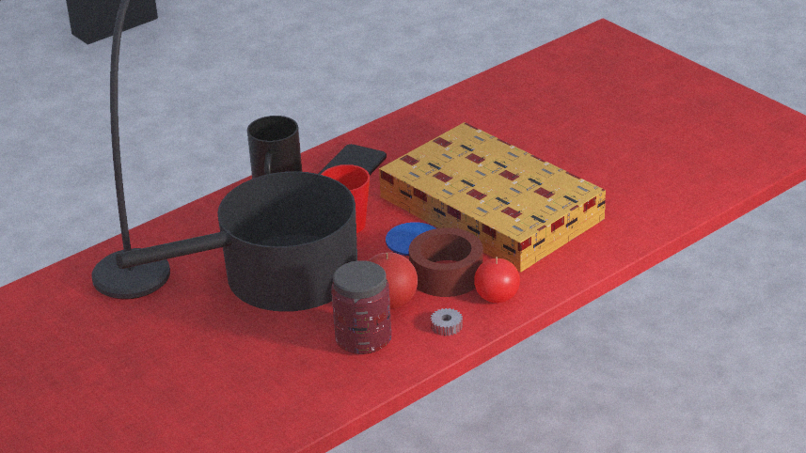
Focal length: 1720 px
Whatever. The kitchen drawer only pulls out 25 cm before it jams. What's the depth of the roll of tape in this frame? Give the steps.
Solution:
Real span ≈ 10.5 cm
Edge pixels: (410, 262), (482, 262)
Apparent span = 482 − 410 = 72 px
Distance = focal length × real span / apparent span = 1720 × 10.5 / 72 = 250.8 cm
